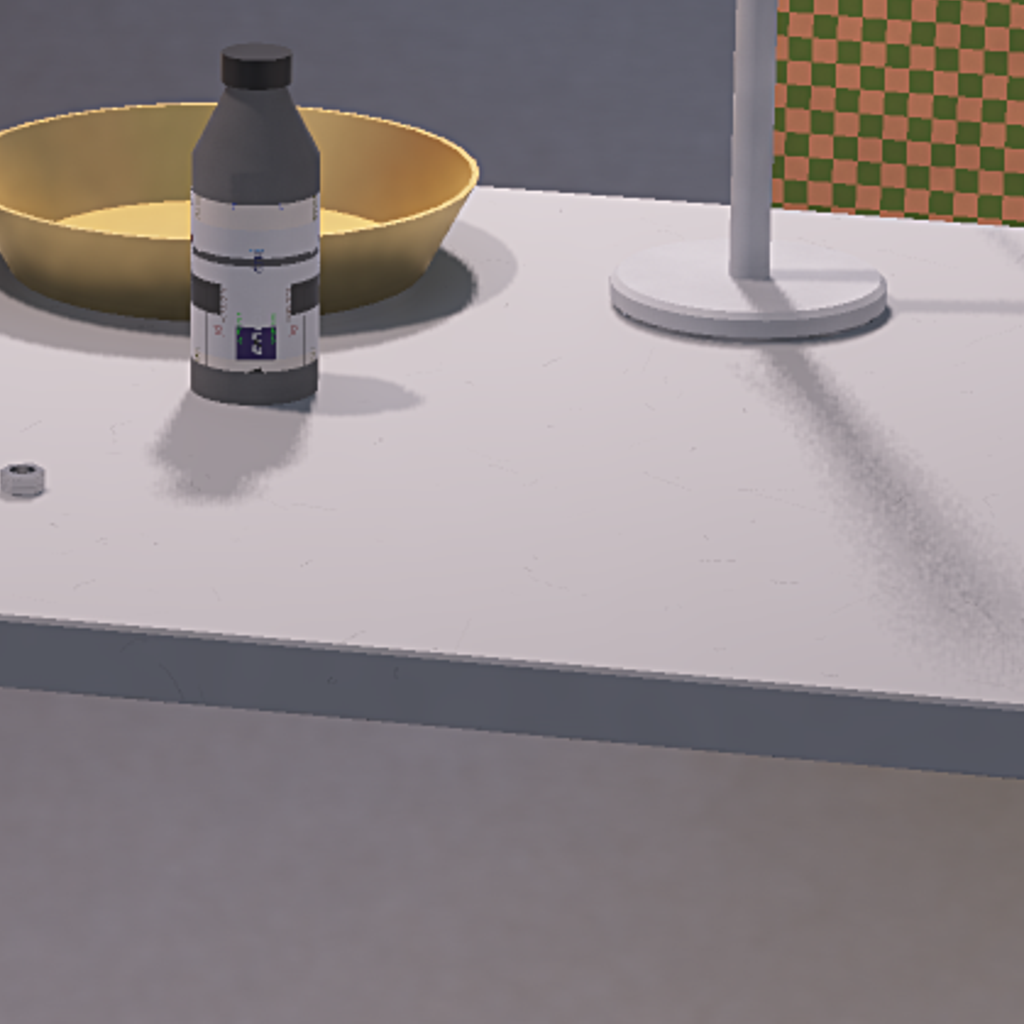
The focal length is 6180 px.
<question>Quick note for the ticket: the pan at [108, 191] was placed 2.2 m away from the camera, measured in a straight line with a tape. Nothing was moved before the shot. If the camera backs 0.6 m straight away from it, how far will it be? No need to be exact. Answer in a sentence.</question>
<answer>Going by the figure you gave, it's 2.8 m.</answer>
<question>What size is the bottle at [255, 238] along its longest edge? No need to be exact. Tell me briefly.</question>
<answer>0.1 m end to end.</answer>
